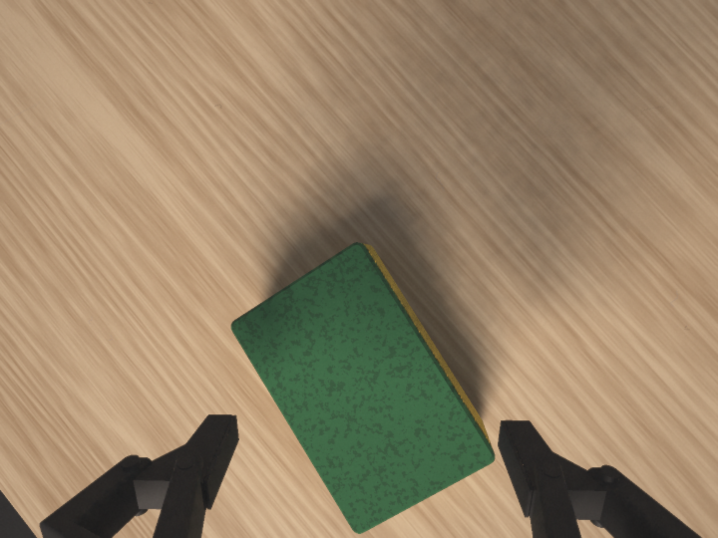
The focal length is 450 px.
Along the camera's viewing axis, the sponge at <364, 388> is 16 centimetres out.
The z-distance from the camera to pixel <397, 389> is 15.9 centimetres.
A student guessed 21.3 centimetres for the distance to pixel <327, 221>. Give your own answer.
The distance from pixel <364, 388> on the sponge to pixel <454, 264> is 6.5 centimetres.
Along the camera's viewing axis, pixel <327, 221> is 19.5 centimetres out.
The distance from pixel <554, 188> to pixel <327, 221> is 9.5 centimetres.
